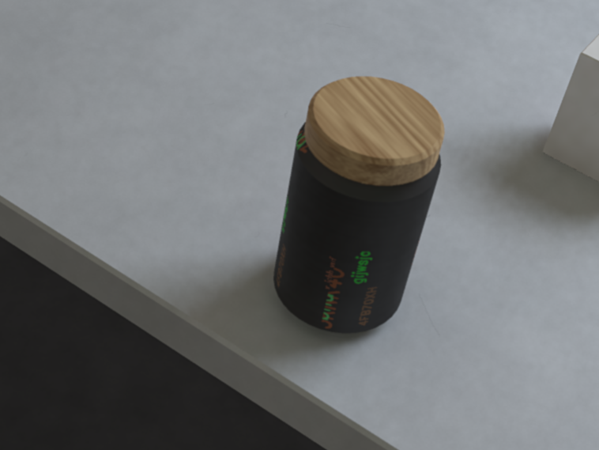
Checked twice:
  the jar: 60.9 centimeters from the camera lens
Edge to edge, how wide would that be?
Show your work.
Distance = 60.9 cm (given)
Opposite edges: (288, 193), (425, 216)
Span in pixels = sqrt((425 - 288)^2 + (216 - 193)^2) = 139 px
Focal length ≈ 1050 px
Physical span = distance * span in pixels / focal length = 60.9 * 139 / 1050 = 8.1 cm
